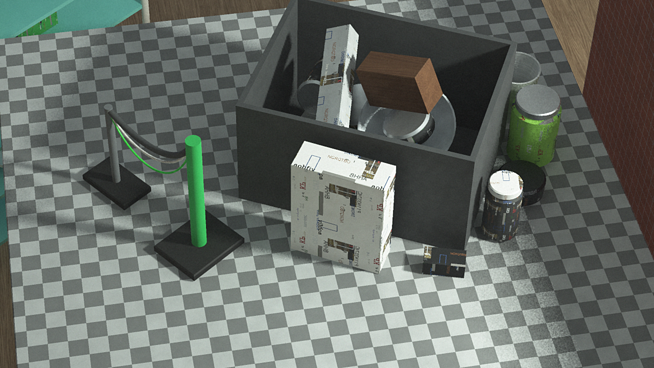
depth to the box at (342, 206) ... 8.4 feet
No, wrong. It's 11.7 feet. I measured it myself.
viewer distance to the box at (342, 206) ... 11.7 feet
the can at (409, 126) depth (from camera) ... 12.2 feet
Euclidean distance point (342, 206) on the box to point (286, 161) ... 0.7 feet
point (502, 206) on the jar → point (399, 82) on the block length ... 1.2 feet
